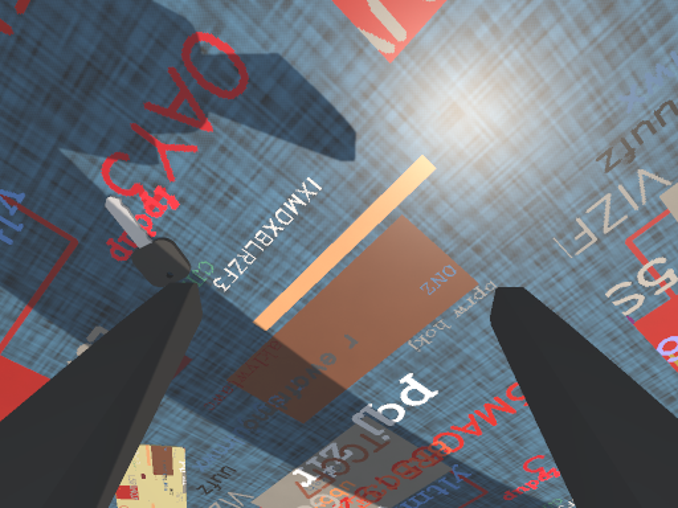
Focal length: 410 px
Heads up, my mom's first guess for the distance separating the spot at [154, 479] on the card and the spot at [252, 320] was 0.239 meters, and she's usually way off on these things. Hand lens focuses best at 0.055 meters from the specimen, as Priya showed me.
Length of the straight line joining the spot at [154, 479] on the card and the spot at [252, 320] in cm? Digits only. 17.5
